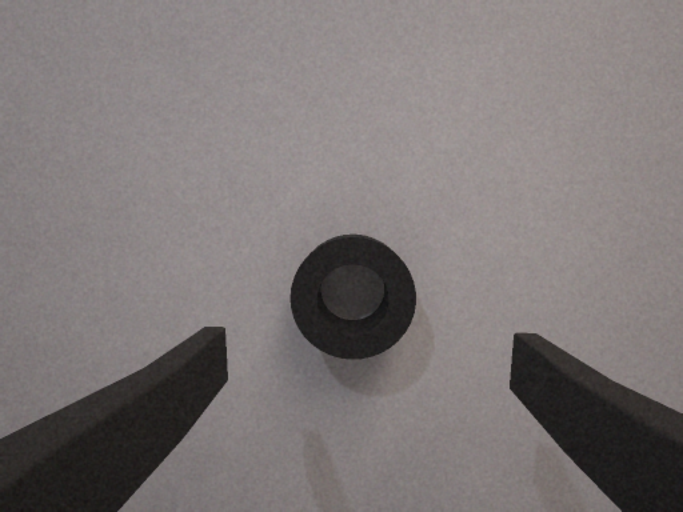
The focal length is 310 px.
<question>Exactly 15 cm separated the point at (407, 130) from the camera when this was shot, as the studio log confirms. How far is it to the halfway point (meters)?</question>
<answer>0.075 m</answer>
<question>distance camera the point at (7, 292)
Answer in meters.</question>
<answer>0.167 m</answer>
